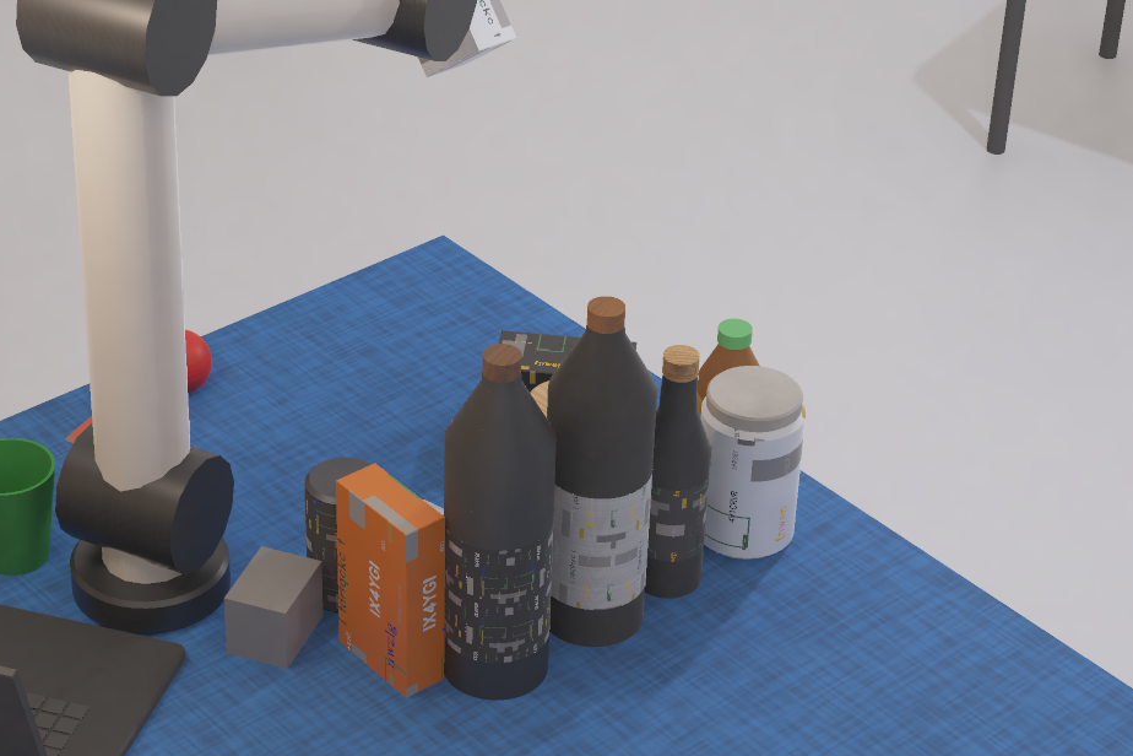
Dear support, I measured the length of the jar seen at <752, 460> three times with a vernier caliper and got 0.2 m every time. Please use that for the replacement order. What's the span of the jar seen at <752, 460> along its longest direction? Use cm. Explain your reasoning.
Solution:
Real span = 20.0 cm (your figure)
There's nothing to calculate: the length is 20.0 cm.
